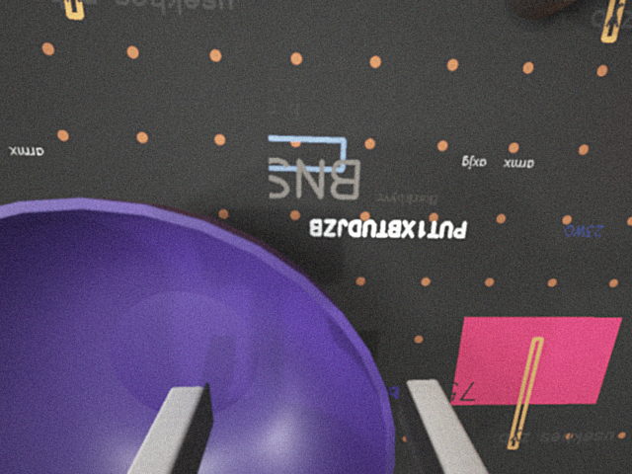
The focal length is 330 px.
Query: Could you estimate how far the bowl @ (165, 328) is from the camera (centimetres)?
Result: Its depth is about 17 cm.
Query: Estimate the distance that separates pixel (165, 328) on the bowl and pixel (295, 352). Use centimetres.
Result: roughly 6.9 cm
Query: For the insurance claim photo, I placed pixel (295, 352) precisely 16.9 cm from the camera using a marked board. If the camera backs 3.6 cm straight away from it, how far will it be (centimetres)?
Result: Going by the figure you gave, it's 20.5 cm.
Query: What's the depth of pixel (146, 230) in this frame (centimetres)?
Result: Depth: 13.3 cm.
